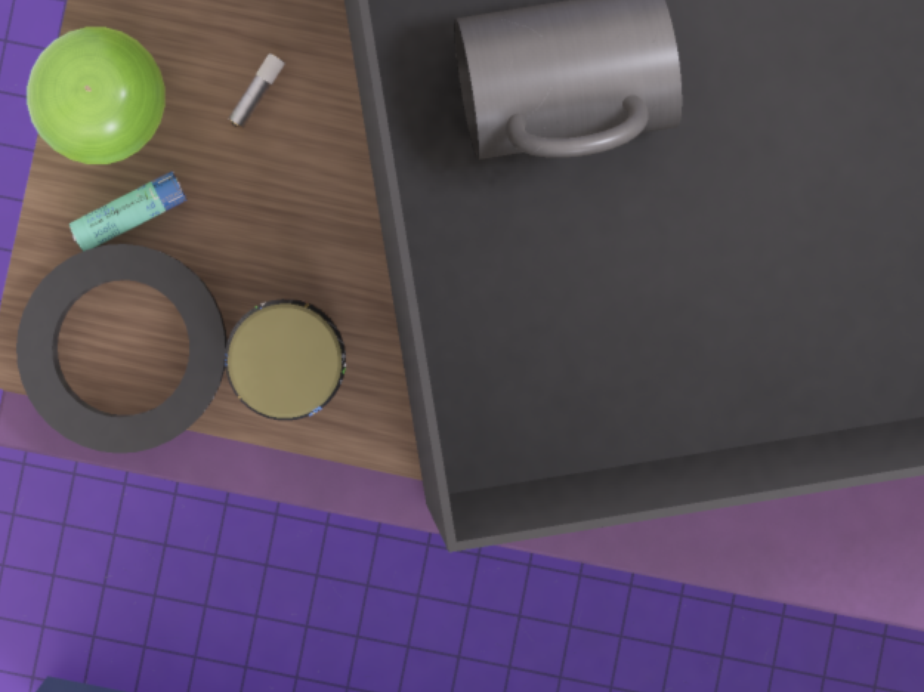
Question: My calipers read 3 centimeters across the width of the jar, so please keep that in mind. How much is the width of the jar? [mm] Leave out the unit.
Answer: 30

